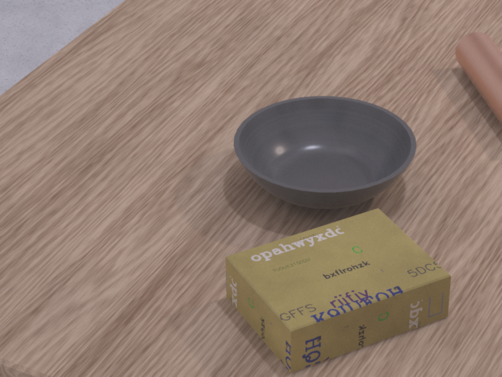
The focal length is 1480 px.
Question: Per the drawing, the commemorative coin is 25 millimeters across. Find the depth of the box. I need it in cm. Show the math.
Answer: Physical size: about 10.0 cm
Edge pixels: (245, 319), (427, 254)
Apparent size = sqrt((427 - 245)^2 + (319 - 254)^2) = 193 px
Distance = focal length * physical size / apparent size = 1480 * 10.0 / 193 = 76.7 cm
